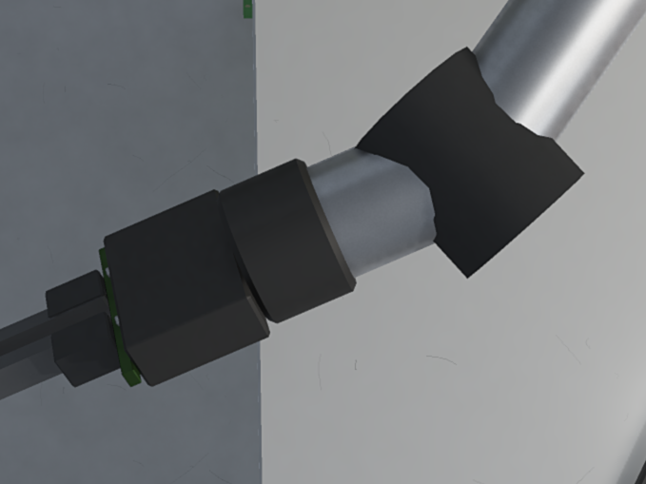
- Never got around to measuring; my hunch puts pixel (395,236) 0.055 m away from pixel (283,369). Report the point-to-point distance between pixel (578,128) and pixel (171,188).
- Around 0.838 m
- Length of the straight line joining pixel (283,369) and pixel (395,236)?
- Around 0.334 m
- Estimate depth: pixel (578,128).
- Around 0.973 m
